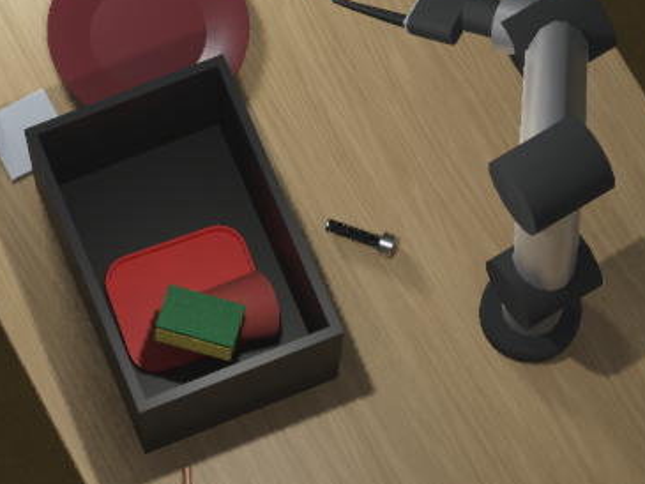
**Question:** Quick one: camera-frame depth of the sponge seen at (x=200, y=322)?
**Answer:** Approx. 3.54 m.

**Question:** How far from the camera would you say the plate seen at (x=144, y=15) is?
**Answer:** Approx. 3.82 m.

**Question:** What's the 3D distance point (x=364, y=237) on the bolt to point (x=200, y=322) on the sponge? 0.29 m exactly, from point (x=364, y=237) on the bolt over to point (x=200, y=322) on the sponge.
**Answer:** 0.29 m.

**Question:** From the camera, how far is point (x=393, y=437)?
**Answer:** Approx. 3.69 m.

